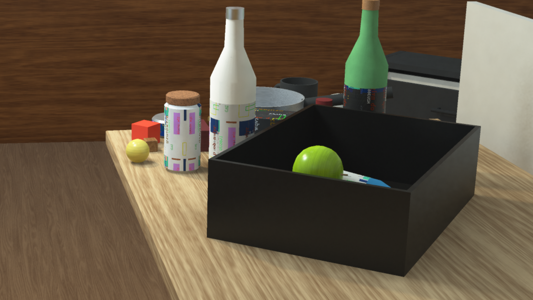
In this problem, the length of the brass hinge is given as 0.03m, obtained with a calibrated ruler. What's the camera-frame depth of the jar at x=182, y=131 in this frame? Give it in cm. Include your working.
Real span ≈ 14.3 cm
Edges: (182, 90), (182, 172)
Apparent span = 172 - 90 = 82 px
Focal length ≈ 1030 px
Depth = focal length × real span / apparent span = 1030 × 14.3 / 82 = 179.6 cm
